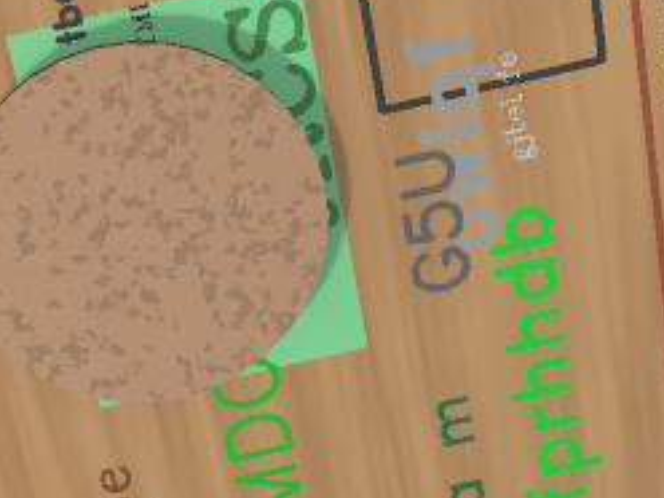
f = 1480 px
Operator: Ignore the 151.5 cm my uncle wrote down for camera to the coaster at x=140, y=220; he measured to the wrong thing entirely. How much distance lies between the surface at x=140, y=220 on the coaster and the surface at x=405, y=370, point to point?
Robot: Roughly 7.6 cm.
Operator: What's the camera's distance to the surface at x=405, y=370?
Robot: About 36.1 cm.
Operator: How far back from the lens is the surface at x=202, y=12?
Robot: I'd say 32.5 cm.
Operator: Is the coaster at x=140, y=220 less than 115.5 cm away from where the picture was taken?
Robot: yes
